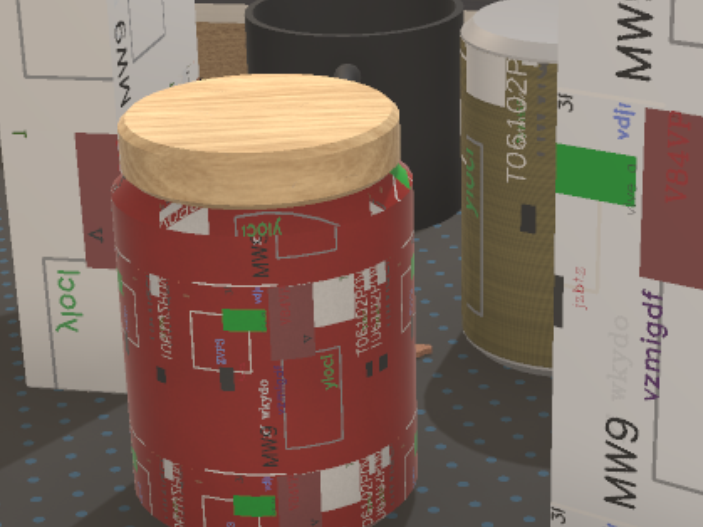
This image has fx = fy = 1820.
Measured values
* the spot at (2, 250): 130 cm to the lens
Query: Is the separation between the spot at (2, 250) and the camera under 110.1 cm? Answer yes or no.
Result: no
